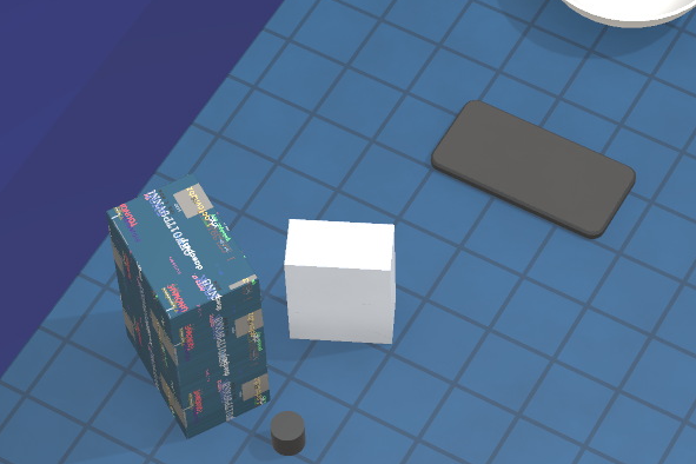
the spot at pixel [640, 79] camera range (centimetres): 206
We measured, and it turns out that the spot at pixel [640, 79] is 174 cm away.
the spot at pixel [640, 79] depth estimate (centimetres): 174
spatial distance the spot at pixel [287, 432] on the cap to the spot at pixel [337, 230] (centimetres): 12
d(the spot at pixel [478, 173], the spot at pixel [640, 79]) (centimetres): 13
